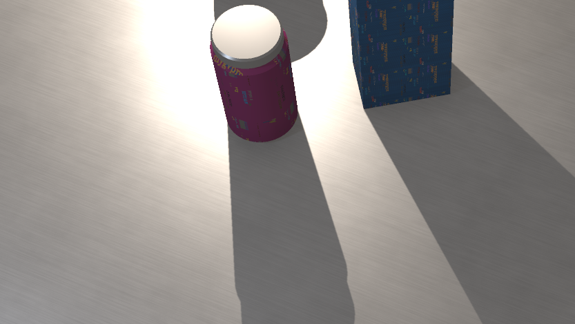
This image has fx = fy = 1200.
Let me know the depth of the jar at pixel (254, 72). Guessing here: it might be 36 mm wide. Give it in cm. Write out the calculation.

Actual span ≈ 7.4 cm
Edge pixels: (217, 82), (290, 64)
Span in the image = sqrt((290 - 217)^2 + (82 - 64)^2) = 75 px
Depth = focal length * actual span / span in the image = 1200 * 7.4 / 75 = 118.4 cm
